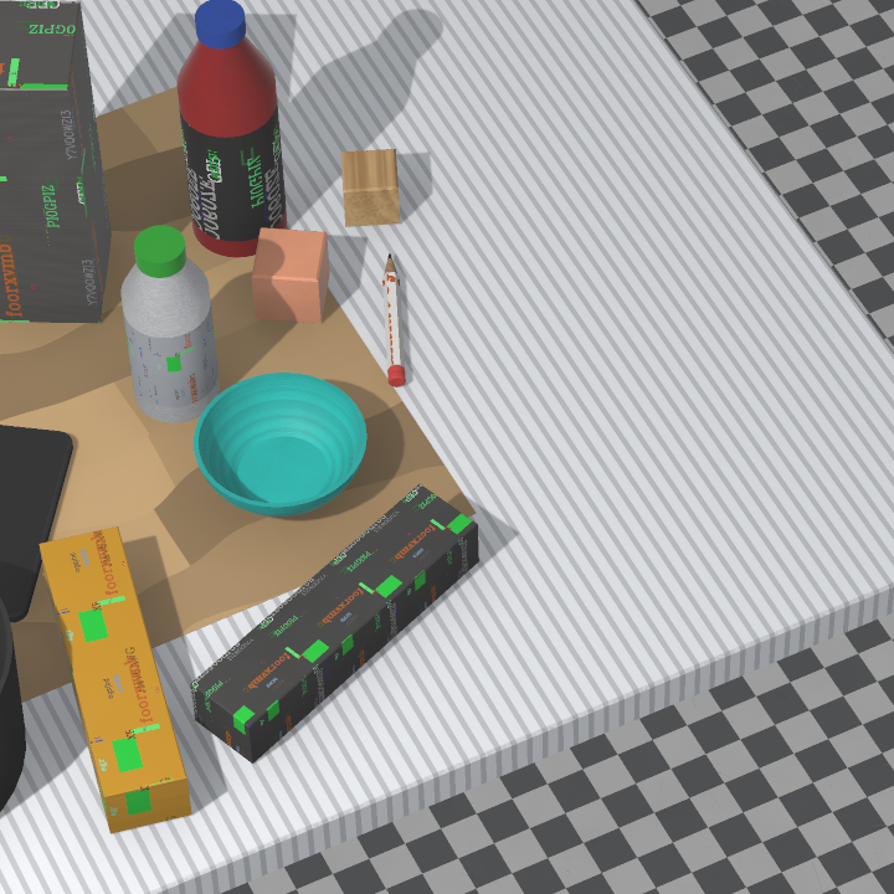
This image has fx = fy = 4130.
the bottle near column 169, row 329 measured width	0.05m
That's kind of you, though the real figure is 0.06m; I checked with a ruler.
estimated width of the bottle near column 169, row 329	0.06m
